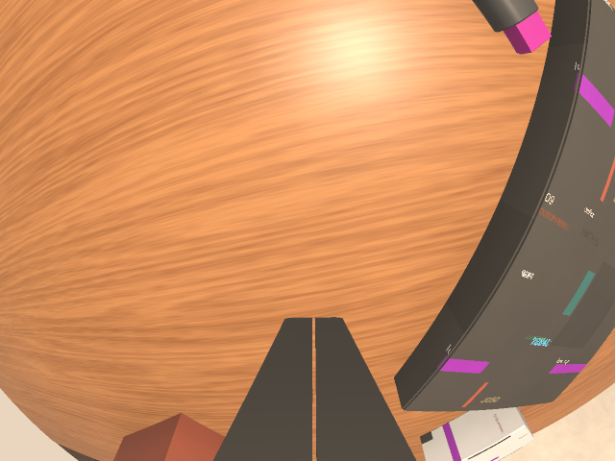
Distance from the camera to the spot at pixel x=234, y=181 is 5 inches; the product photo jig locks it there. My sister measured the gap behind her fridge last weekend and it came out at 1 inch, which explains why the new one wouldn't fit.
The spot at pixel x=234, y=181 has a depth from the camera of 5 inches.
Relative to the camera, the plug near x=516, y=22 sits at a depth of 3 inches.
